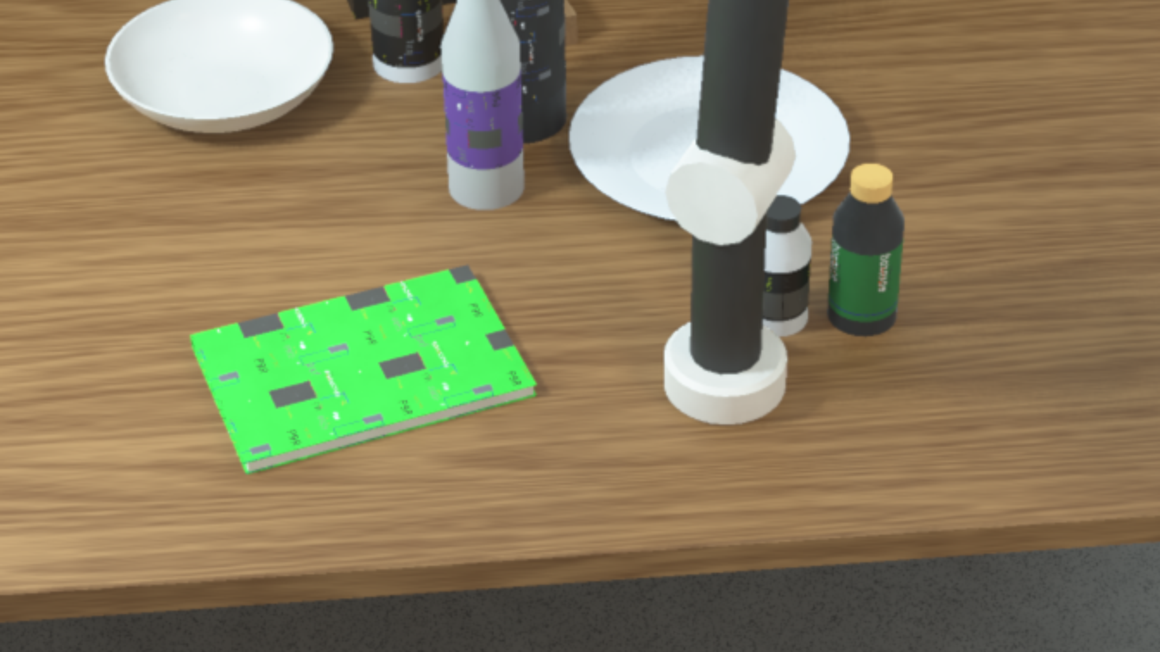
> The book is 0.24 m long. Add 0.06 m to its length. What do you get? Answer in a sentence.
Going by the figure you gave, it's 0.3 m.
